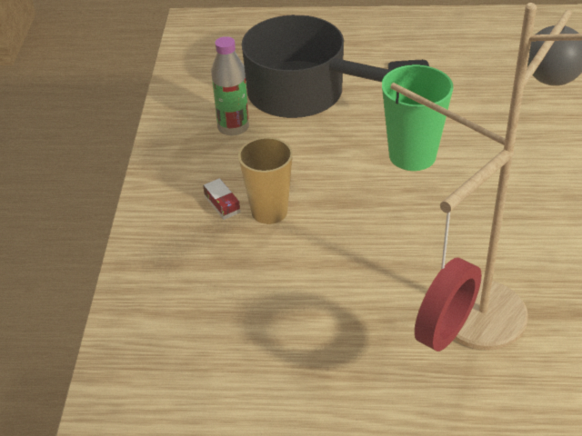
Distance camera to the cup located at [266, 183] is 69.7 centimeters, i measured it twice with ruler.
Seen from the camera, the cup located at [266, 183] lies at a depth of 69.7 centimeters.
